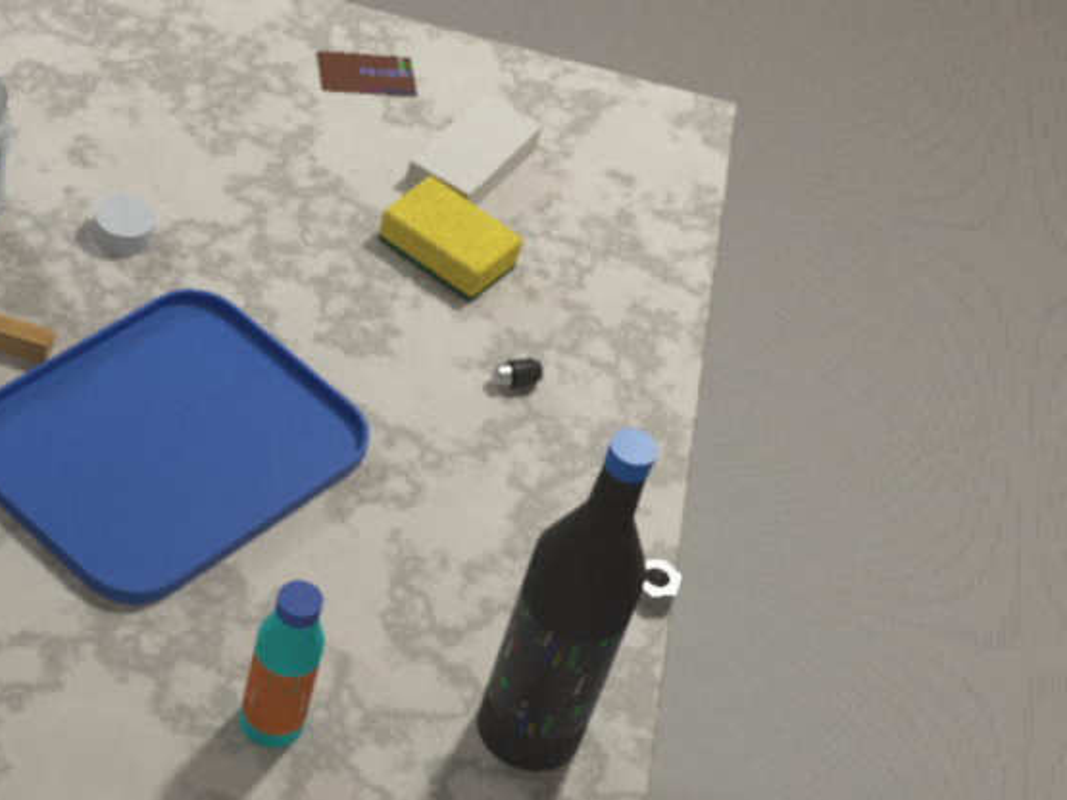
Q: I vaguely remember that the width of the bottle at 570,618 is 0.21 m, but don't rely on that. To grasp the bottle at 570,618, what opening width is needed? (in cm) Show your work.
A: Depth ≈ 160.4 cm
Edge pixels: (523, 579), (630, 617)
Apparent size = √((630 - 523)² + (617 - 579)²) = 114 px
Focal length ≈ 2460 px
True size = depth × apparent size / focal length = 160.4 × 114 / 2460 = 7.4 cm
